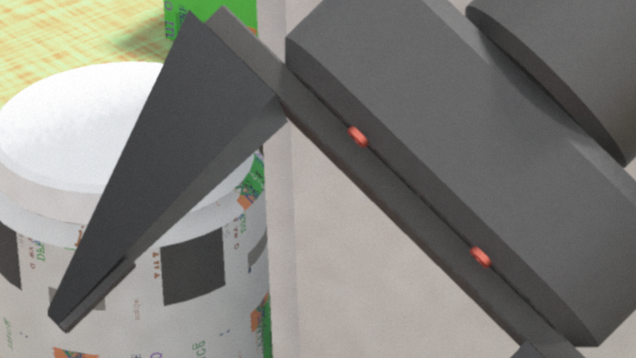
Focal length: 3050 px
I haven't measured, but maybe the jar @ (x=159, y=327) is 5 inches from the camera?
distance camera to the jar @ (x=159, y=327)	36.5 inches
